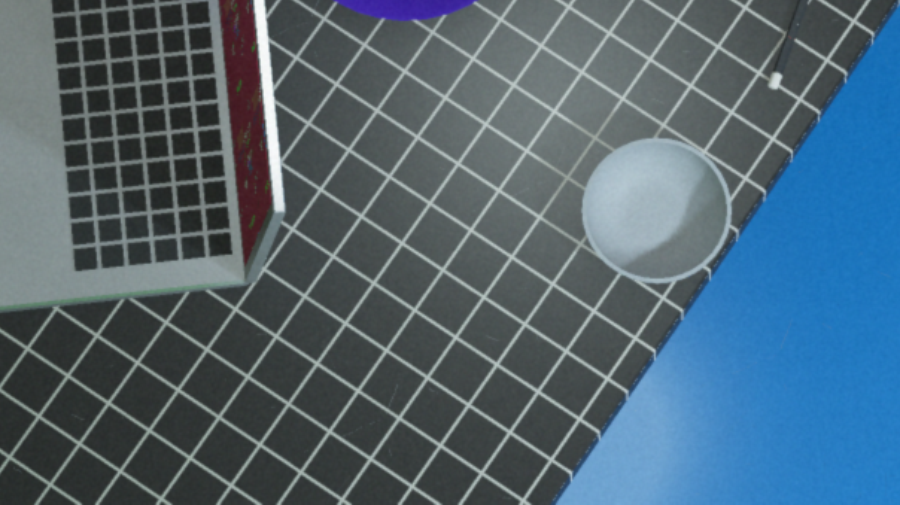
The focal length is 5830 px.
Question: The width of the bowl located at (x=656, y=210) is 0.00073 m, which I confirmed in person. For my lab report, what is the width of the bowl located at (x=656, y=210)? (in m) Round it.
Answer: I think there's been a mix-up: it looks like 0.1 m, not 0.00073 m.

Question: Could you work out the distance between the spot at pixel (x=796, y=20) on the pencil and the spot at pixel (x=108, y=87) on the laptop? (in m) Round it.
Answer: 0.5 m.

